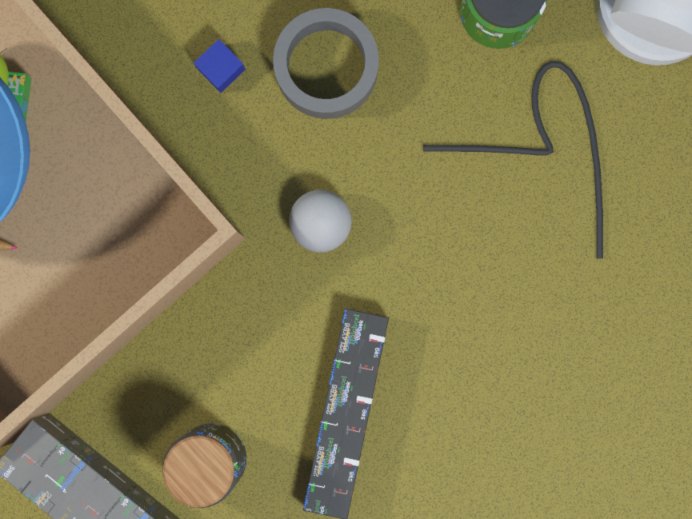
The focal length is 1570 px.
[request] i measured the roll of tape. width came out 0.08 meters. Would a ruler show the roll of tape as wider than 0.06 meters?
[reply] Yes.
